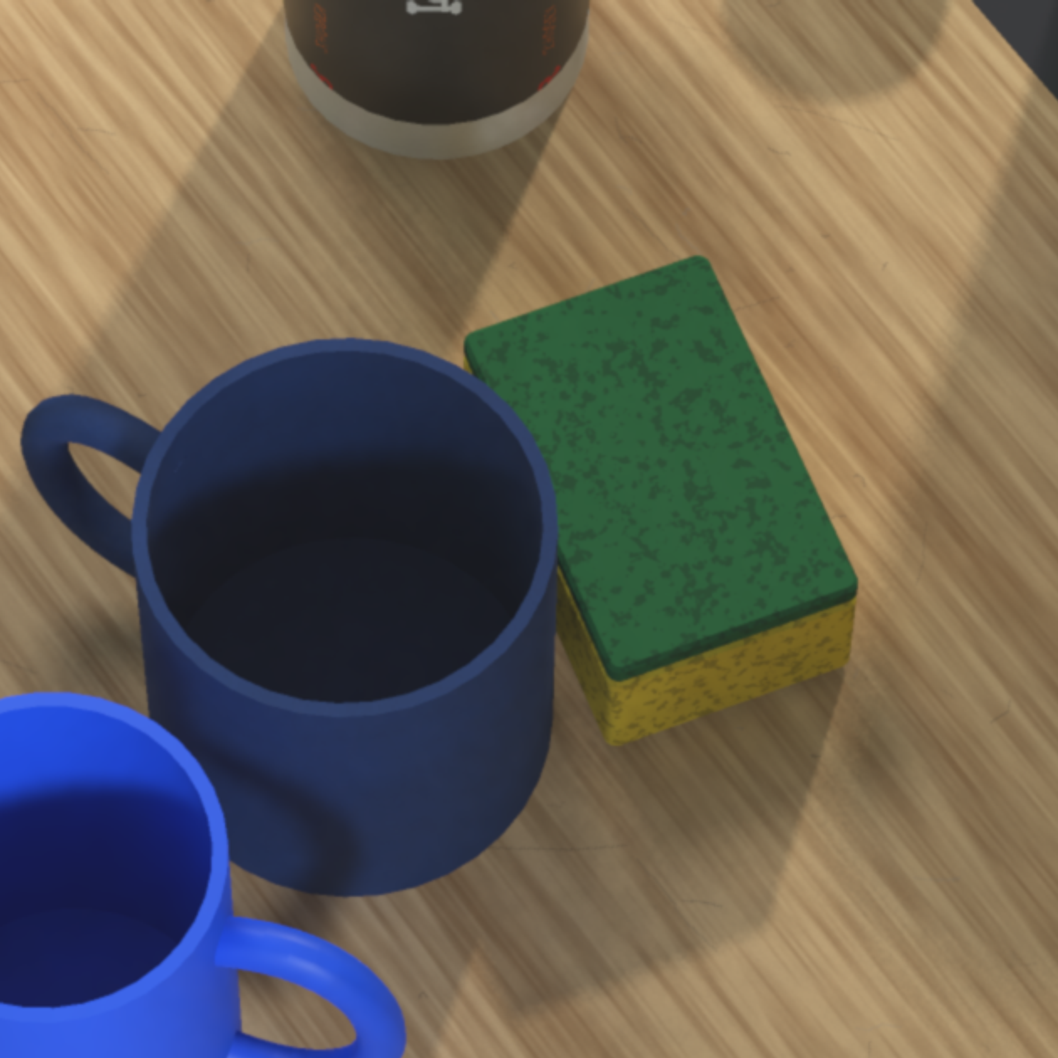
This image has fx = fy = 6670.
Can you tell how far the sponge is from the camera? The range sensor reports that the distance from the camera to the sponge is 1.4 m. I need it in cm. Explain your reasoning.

Depth ≈ 140.0 cm (given)
No estimate is needed, so the answer is 140.0 cm.
